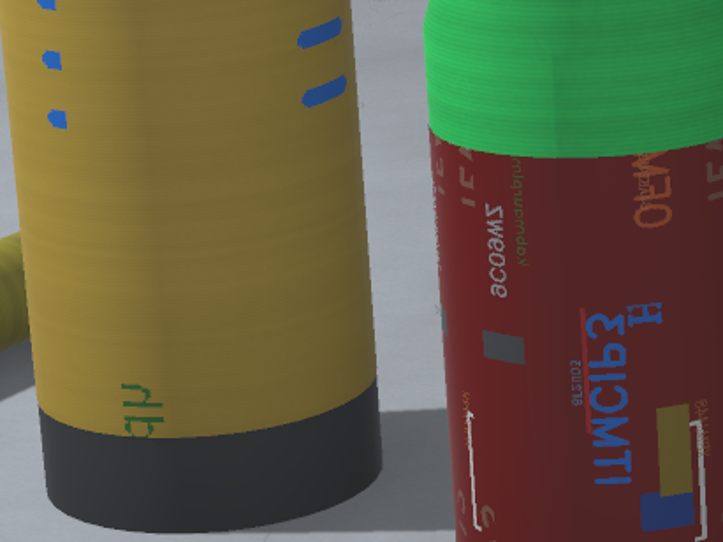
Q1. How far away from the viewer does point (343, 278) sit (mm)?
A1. roughly 542 mm

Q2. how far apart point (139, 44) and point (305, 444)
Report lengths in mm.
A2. roughly 66 mm

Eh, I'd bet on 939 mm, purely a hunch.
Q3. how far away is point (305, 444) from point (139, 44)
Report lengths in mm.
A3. roughly 66 mm

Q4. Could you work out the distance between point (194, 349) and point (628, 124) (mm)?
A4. roughly 118 mm

